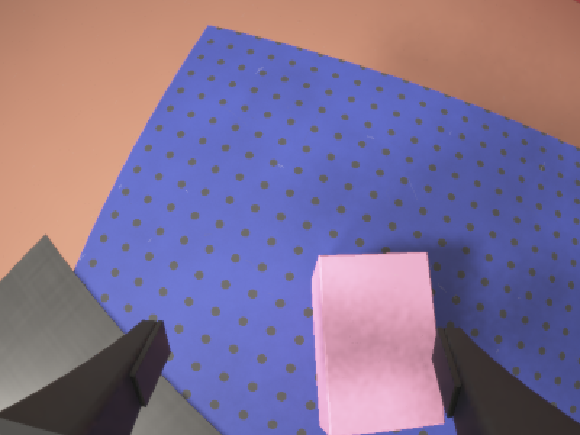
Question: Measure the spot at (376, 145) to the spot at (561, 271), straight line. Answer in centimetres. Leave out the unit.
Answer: 14.6

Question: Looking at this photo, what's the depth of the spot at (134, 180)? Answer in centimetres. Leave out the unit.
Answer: 25.8

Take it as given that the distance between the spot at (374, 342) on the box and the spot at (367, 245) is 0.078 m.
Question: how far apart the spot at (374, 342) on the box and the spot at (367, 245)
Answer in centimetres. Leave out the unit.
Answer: 7.8

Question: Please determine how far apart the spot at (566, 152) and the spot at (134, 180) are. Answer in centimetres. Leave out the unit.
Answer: 29.8

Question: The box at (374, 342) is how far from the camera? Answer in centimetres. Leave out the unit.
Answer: 17.9

